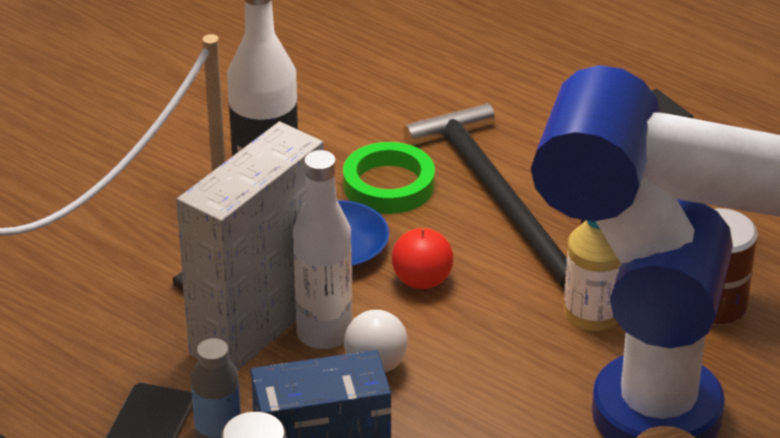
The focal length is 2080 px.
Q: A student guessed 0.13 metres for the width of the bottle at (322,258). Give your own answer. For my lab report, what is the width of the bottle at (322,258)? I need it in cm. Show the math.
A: Distance ~ 214.8 cm
Endpoints: (293, 250), (350, 248)
Apparent size = sqrt((350 - 293)**2 + (250 - 248)**2) = 57 px
Real size = distance * apparent size / focal length = 214.8 * 57 / 2080 = 5.9 cm
